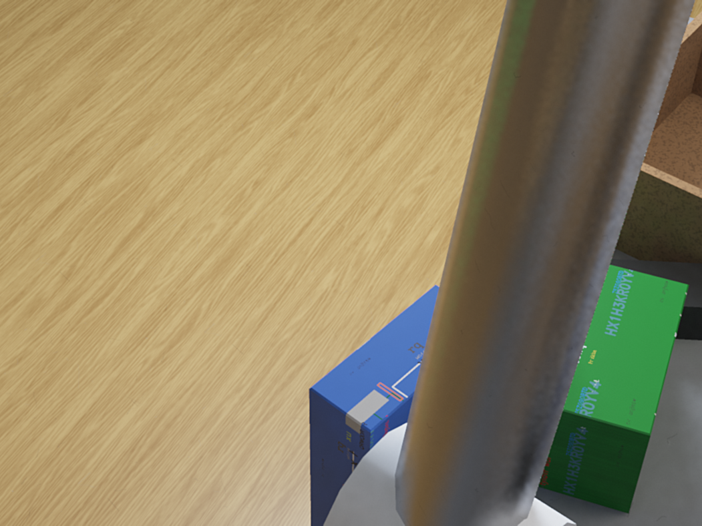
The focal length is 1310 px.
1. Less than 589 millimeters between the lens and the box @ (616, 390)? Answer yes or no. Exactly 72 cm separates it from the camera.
no
